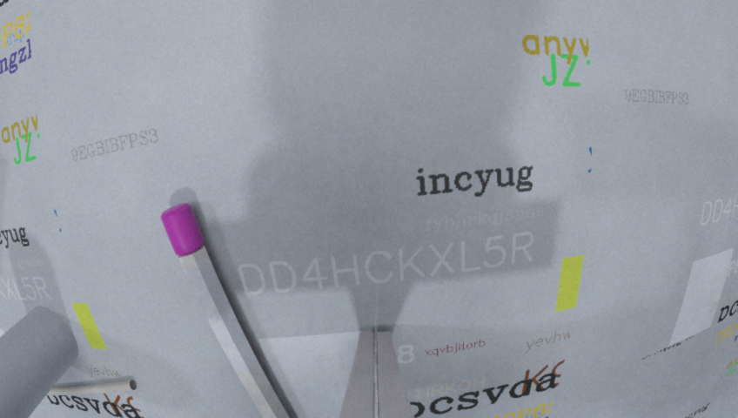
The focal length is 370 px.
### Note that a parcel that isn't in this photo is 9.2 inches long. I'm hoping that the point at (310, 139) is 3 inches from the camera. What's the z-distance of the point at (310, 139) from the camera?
That's 3.9 inches.

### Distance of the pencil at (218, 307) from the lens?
I'd estimate 4 inches.

